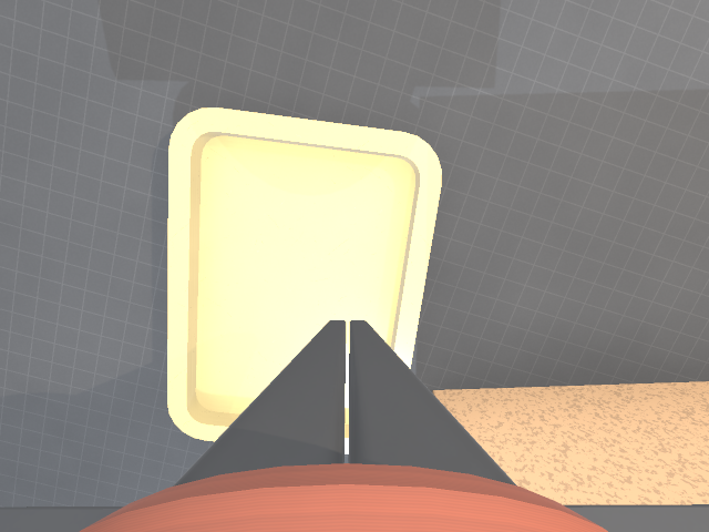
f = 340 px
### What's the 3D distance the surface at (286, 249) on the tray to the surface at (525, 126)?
roughly 102 mm

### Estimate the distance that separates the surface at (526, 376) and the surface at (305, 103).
It's about 146 mm.

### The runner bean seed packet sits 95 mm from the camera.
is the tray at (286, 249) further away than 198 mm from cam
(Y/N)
N

